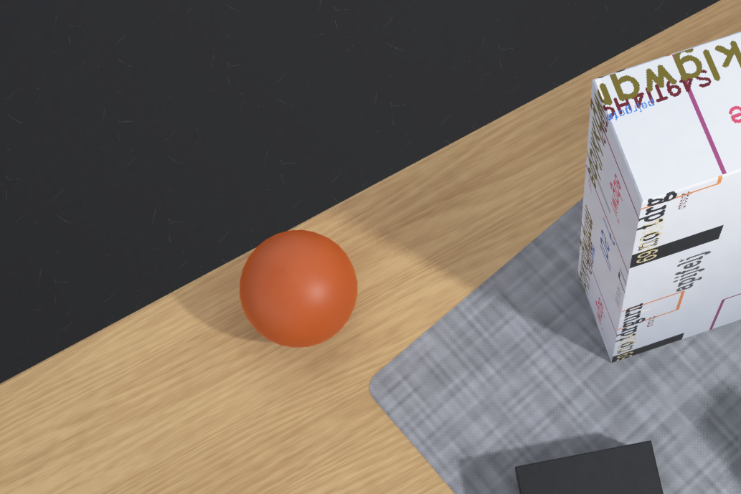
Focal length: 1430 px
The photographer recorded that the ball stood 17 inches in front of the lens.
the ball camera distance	17 inches
